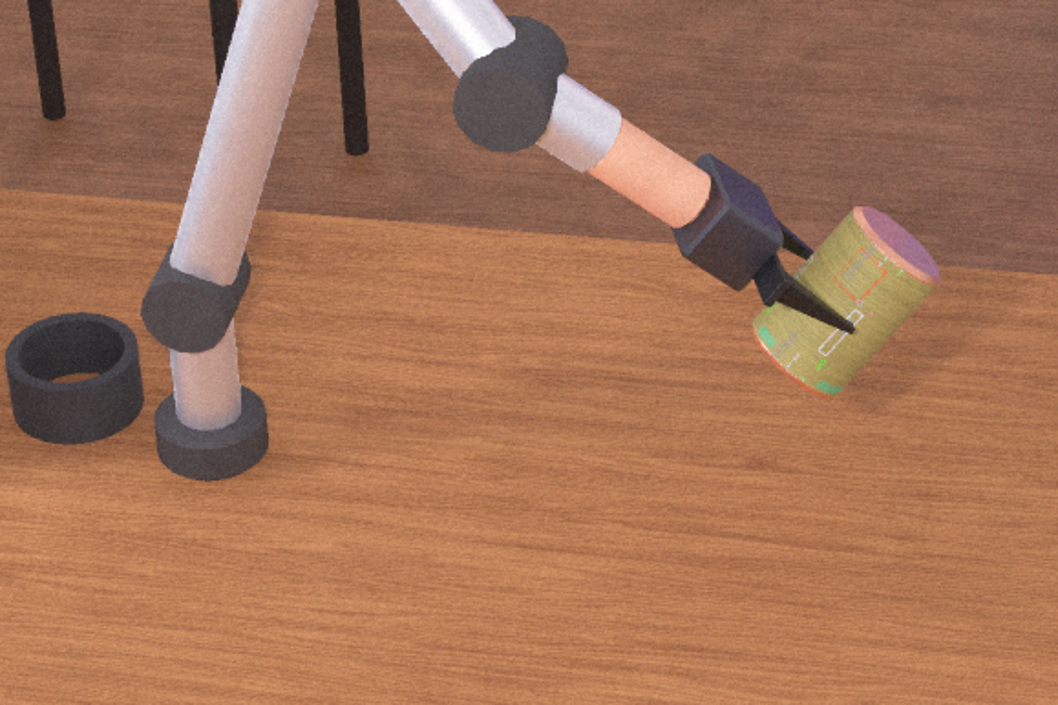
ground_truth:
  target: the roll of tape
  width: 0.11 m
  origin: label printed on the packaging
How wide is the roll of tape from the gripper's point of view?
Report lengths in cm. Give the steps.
True size ≈ 11.0 cm (from the question)
There's nothing to calculate: the width is 11.0 cm.
